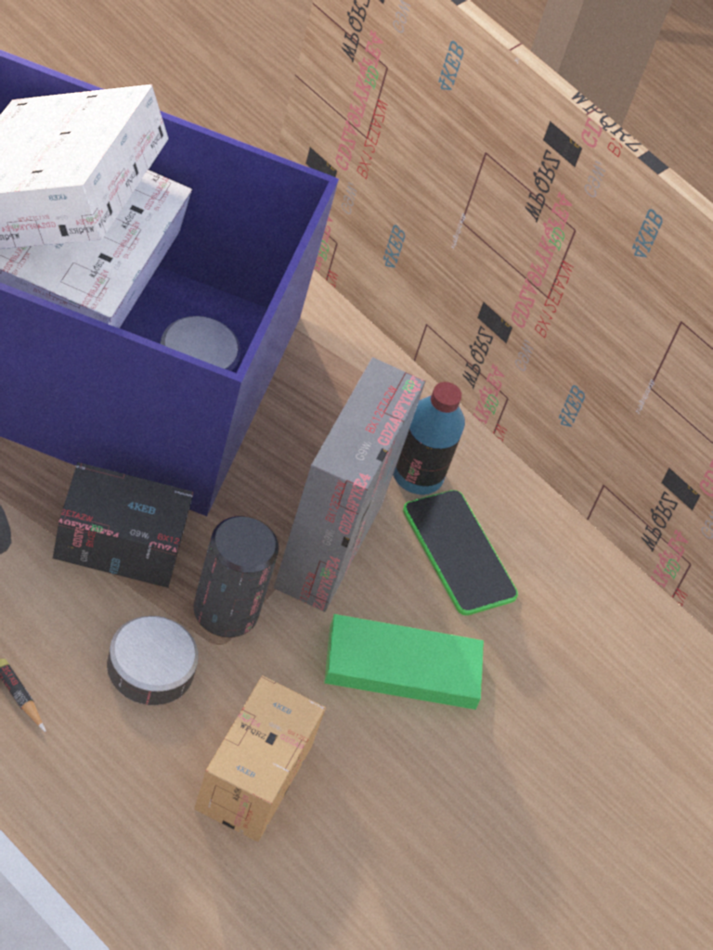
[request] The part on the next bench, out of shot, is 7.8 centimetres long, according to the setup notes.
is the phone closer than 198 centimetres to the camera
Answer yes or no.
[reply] No
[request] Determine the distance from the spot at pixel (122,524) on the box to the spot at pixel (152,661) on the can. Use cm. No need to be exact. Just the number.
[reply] 14
